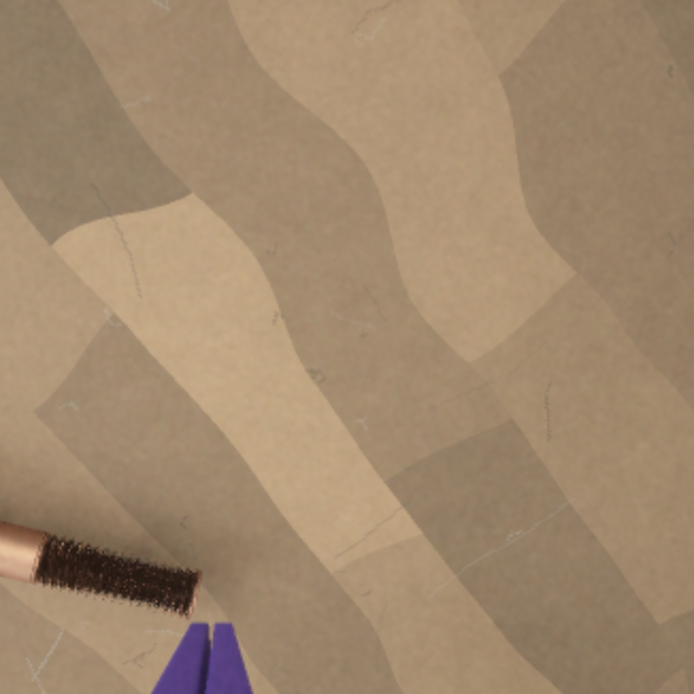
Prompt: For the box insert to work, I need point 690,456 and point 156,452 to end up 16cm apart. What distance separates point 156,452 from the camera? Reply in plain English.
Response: About 16.2cm.

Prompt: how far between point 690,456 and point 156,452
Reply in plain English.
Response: roughly 12.3cm

